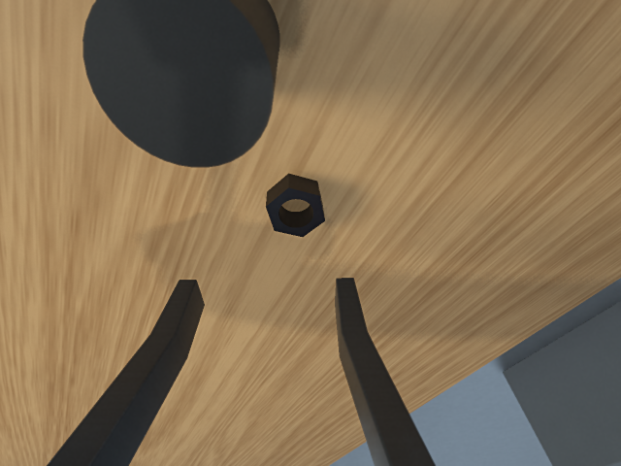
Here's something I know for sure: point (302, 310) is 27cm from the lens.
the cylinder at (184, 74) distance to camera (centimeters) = 8
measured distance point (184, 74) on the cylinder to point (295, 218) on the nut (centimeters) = 13
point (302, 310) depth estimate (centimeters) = 27
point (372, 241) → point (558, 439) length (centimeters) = 214
